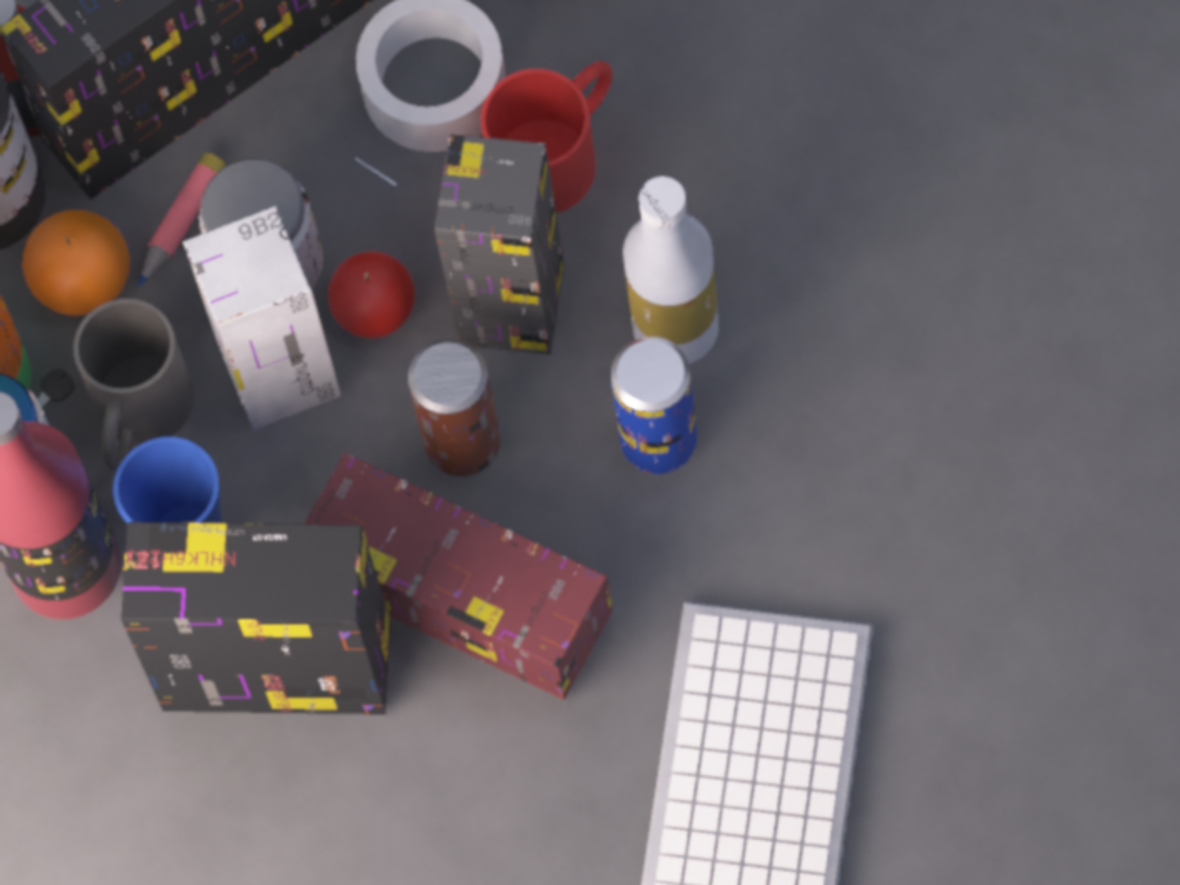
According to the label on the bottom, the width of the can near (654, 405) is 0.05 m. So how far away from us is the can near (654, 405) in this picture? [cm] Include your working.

Physical size ≈ 5.0 cm (given)
Opposite edges: (616, 409), (692, 401)
Apparent size = sqrt((692 - 616)^2 + (409 - 401)^2) = 76 px
Focal length ≈ 5030 px
Distance = focal length * physical size / apparent size = 5030 * 5.0 / 76 = 330.9 cm
